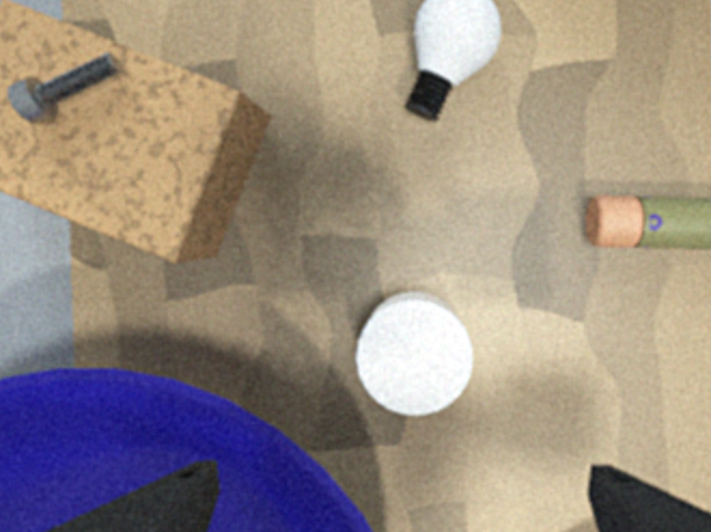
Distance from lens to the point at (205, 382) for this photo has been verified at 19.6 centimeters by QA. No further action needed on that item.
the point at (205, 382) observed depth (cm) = 19.6
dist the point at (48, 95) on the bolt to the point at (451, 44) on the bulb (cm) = 11
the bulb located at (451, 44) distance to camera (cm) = 15.6
